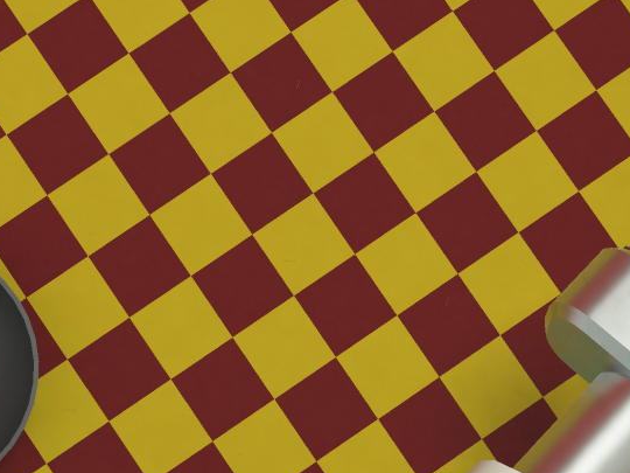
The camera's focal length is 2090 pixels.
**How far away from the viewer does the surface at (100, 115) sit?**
Approx. 4.3 feet.

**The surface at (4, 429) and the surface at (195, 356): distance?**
Approx. 0.4 feet.

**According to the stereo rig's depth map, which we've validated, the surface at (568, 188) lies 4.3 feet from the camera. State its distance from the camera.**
4.3 feet.

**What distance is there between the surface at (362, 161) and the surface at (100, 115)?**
Approx. 0.5 feet.

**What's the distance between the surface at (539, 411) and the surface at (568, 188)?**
Approx. 0.5 feet.

